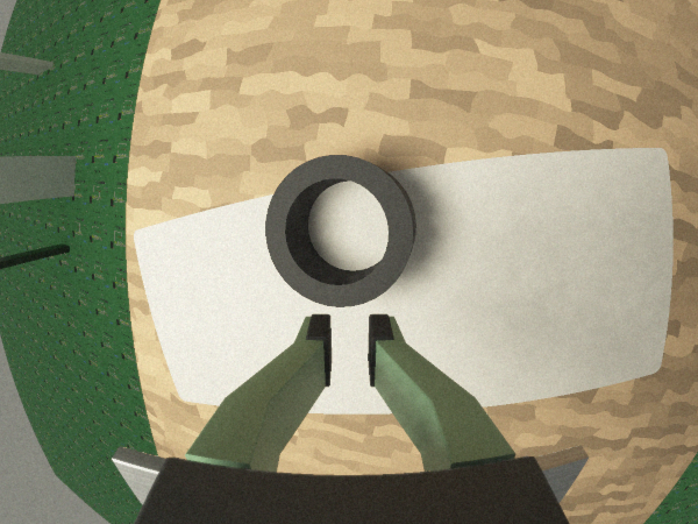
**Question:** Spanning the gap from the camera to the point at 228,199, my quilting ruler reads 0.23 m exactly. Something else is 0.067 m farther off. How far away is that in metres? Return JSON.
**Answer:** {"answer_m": 0.297}

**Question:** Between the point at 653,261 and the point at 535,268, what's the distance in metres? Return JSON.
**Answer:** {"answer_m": 0.096}

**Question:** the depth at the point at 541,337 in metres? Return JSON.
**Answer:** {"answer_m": 0.195}

